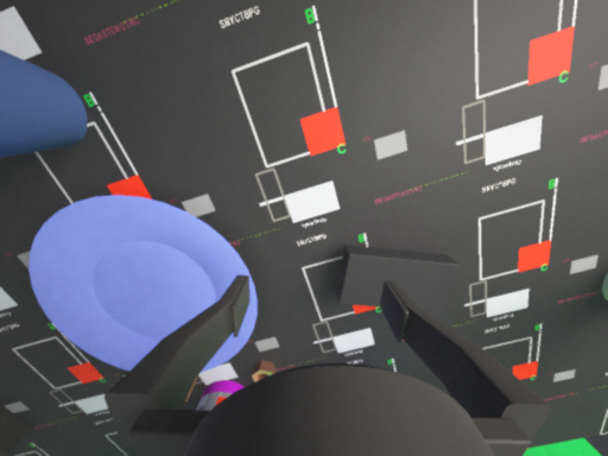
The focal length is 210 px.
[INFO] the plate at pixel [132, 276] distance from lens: 226 millimetres
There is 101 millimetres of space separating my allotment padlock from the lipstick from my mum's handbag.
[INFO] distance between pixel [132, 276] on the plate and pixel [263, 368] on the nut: 185 millimetres
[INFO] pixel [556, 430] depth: 345 millimetres
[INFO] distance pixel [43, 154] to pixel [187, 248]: 142 millimetres
